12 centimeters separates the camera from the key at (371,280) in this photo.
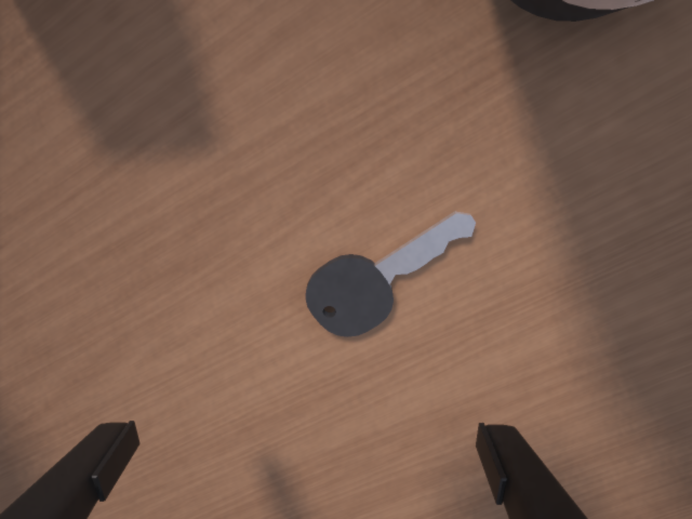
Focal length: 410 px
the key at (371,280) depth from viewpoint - 12 centimeters.
